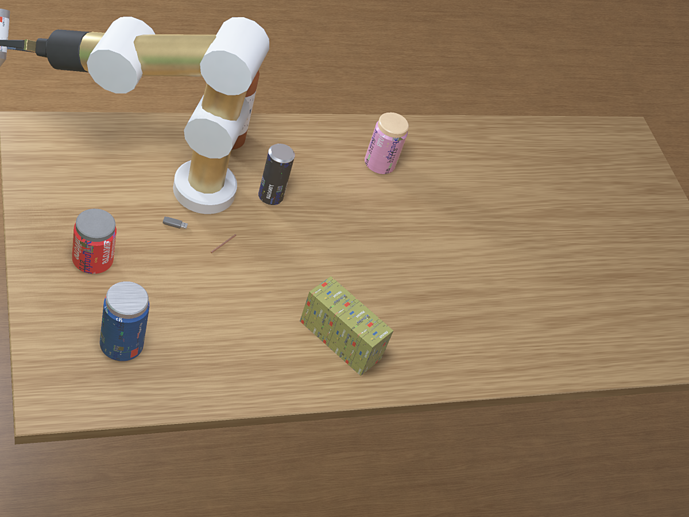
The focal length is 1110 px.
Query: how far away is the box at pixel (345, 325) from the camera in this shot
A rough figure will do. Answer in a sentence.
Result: Measured from the camera, the box at pixel (345, 325) is 2 m away.
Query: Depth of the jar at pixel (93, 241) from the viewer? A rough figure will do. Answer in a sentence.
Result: The distance between the lens and the jar at pixel (93, 241) is 2 m.
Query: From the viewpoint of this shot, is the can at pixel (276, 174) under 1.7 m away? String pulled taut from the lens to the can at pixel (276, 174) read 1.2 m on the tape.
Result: Yes
